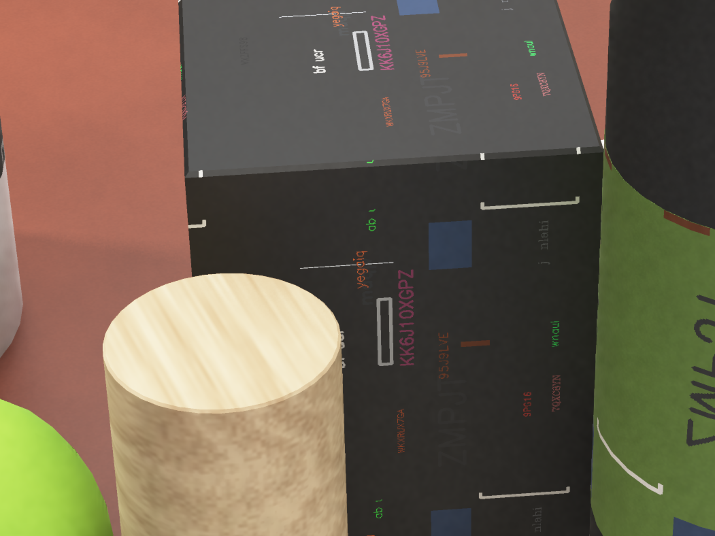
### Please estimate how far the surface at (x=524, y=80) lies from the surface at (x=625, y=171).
7cm

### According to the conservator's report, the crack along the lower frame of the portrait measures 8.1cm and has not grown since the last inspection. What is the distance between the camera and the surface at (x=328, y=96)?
44cm

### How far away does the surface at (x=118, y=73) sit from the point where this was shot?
65cm

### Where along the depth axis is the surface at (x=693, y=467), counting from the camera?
40cm

